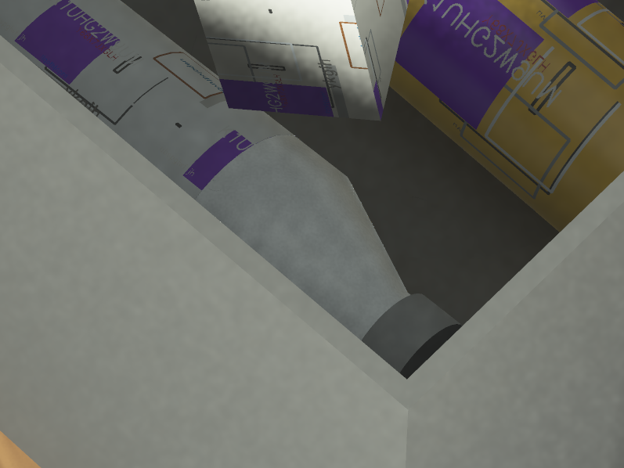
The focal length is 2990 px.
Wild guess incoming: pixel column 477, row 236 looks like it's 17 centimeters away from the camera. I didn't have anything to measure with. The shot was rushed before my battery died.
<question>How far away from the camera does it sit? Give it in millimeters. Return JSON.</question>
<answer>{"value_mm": 814}</answer>
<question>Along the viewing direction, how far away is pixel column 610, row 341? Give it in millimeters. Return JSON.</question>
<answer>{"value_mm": 635}</answer>
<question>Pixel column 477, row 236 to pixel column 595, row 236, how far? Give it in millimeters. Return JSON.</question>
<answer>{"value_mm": 238}</answer>
